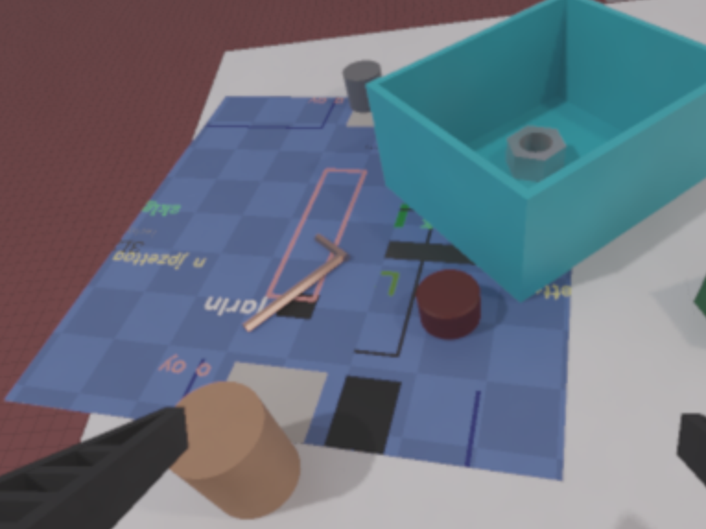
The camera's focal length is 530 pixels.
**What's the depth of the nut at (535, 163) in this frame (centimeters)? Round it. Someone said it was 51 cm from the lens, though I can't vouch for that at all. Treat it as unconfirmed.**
I'd say 38 cm.

